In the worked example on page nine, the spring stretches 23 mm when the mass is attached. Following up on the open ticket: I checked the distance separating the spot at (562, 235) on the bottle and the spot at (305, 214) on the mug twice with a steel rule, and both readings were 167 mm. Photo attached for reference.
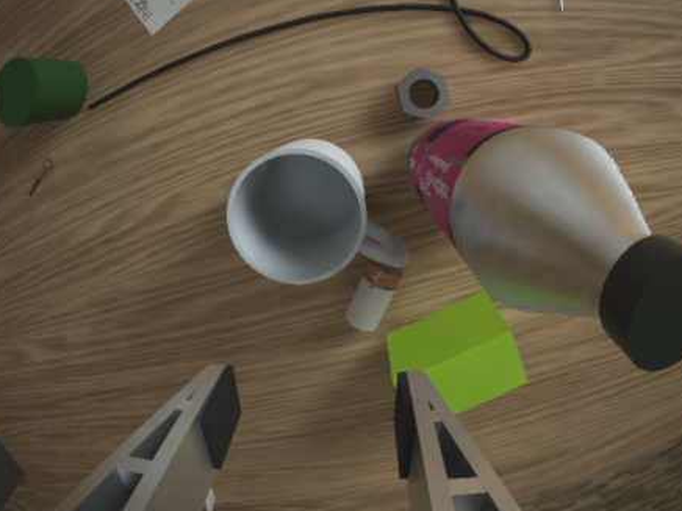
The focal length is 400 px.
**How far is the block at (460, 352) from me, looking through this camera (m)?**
That's 0.204 m.

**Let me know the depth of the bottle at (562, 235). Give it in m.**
0.076 m.

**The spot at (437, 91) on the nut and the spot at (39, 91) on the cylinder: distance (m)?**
I get 0.214 m.

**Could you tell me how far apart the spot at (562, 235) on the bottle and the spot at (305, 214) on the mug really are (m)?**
0.167 m

